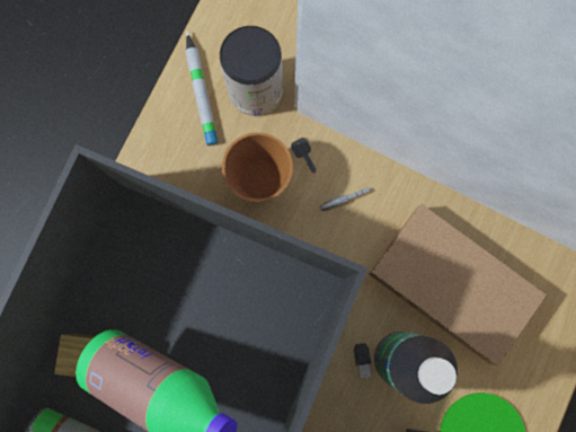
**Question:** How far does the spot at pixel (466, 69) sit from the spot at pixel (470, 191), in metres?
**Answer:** 0.3

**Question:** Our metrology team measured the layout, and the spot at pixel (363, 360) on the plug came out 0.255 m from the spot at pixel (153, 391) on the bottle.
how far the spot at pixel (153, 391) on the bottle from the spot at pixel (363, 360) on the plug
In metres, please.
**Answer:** 0.255

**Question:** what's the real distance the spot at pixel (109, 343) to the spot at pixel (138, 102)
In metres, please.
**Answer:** 1.066

